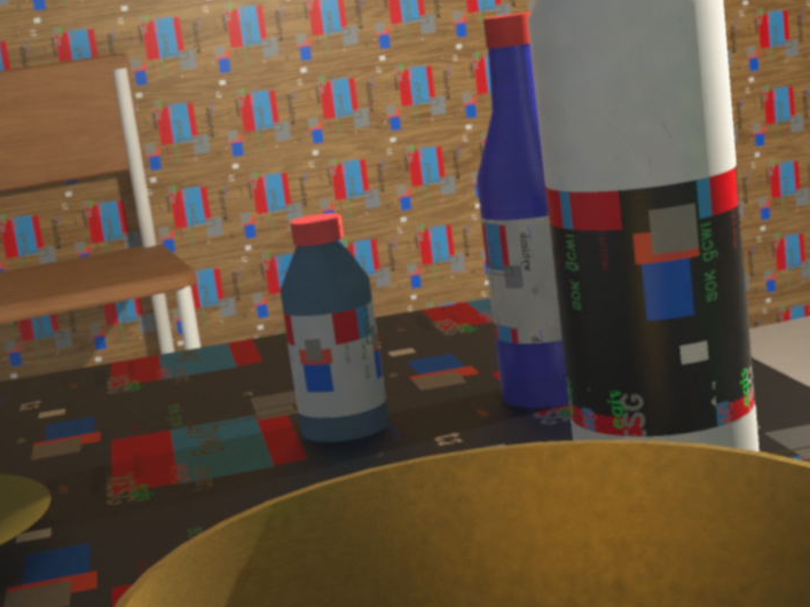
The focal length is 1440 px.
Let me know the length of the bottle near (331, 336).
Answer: It's 13.3 cm long.
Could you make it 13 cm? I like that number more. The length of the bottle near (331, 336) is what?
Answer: Approximately 13.3 cm.
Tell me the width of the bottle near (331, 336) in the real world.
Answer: It measures about 5.2 cm.
